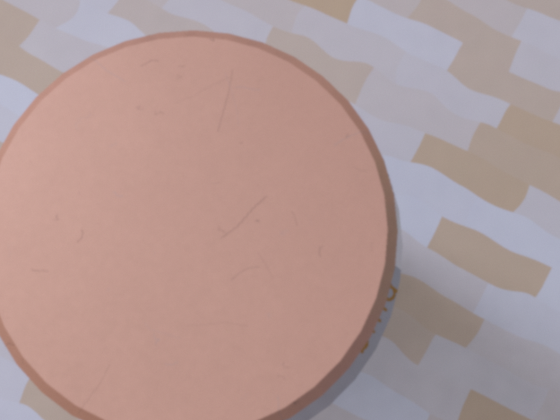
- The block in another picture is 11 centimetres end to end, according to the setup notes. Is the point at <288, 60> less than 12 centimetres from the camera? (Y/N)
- N
